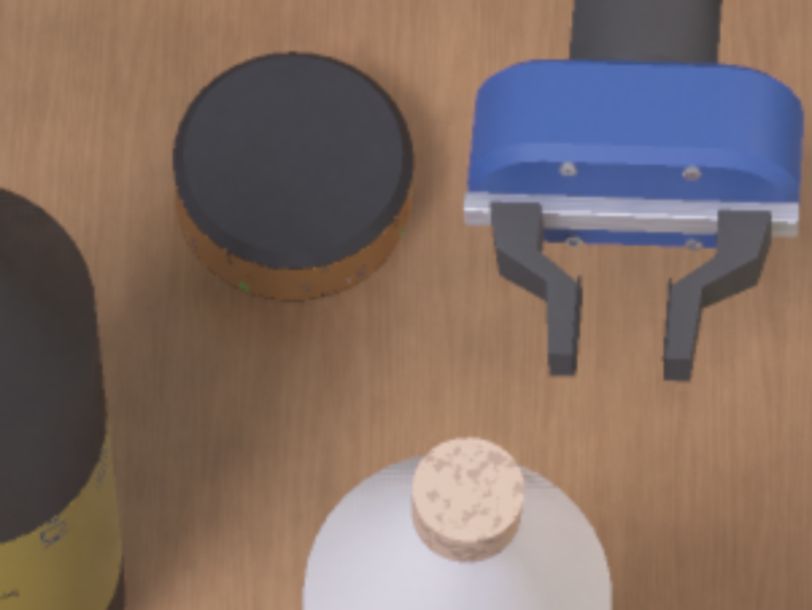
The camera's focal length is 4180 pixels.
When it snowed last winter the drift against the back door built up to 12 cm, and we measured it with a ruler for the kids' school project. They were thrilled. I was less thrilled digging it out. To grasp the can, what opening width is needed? I'd put it at 8 cm.
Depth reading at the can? I'd say 146 cm.
